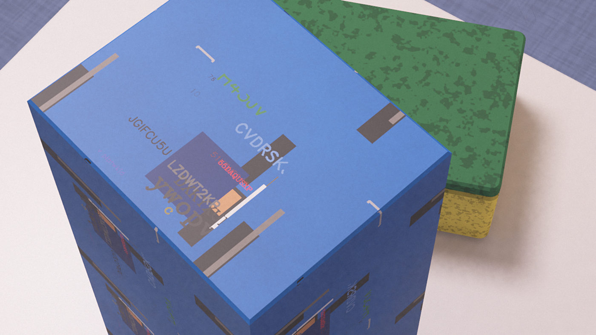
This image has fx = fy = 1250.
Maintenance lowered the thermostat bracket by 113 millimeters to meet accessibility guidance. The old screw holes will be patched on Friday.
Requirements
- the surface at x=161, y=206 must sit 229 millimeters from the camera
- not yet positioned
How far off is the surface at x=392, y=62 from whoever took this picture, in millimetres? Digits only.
475
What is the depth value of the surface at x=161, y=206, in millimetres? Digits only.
296
